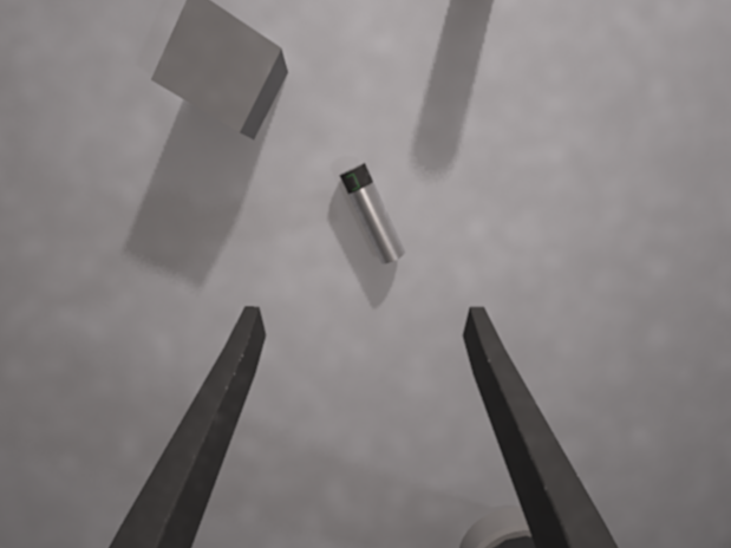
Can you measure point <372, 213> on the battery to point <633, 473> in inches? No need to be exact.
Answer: 14
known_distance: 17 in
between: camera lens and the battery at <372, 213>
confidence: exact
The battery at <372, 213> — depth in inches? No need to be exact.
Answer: 17
